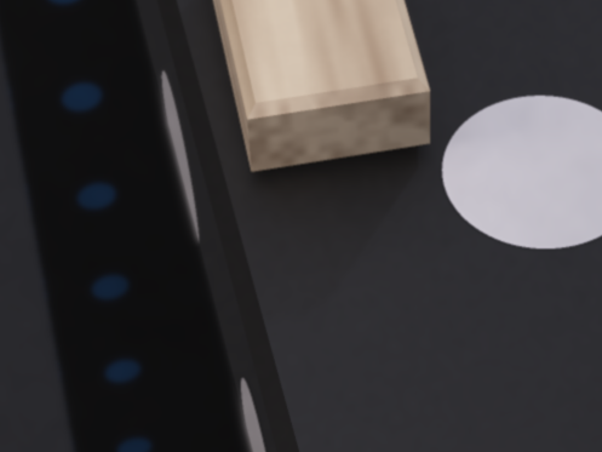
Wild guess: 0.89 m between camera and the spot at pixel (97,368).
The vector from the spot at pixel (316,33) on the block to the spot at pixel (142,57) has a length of 0.64 m.
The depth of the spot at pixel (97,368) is 1.05 m.
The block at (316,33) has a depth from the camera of 0.29 m.
